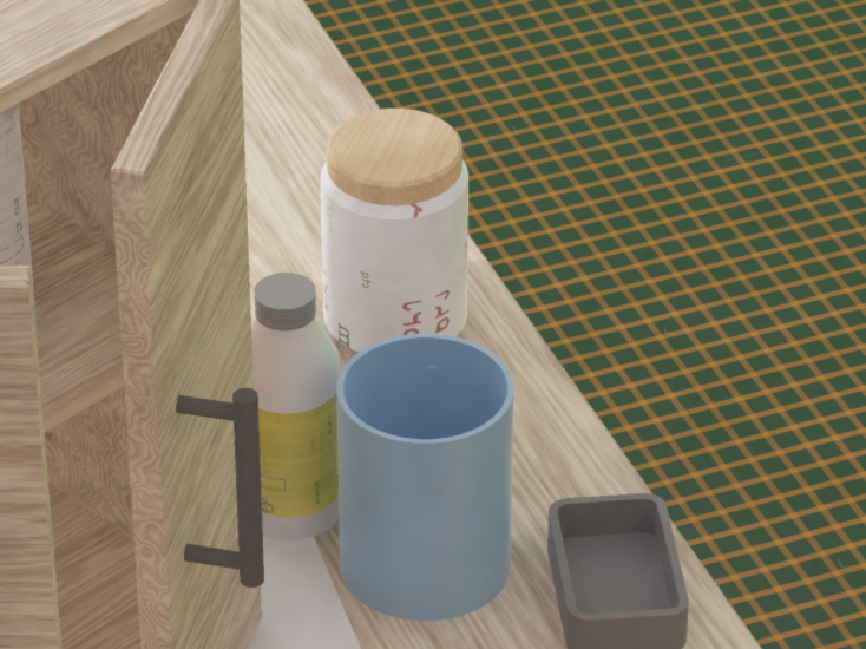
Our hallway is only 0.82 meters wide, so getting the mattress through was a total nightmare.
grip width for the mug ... 0.08 meters
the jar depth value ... 1.95 meters
